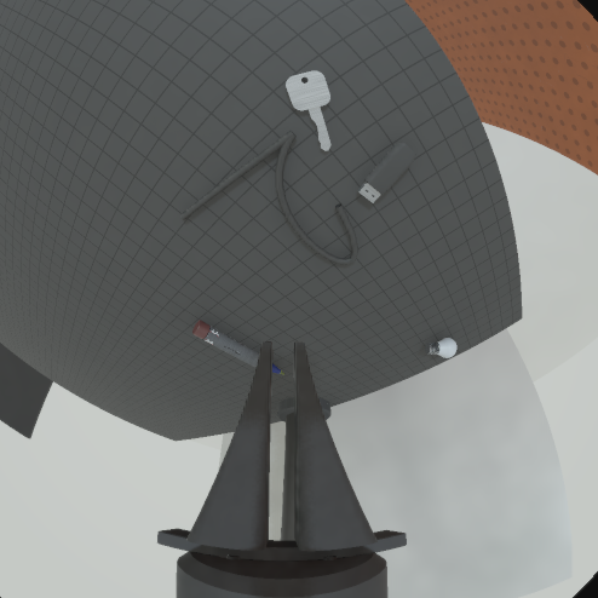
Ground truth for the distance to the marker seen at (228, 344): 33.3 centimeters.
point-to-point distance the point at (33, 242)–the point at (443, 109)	50.5 centimeters.
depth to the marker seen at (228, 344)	33.3 centimeters.
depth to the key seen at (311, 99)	15 centimeters.
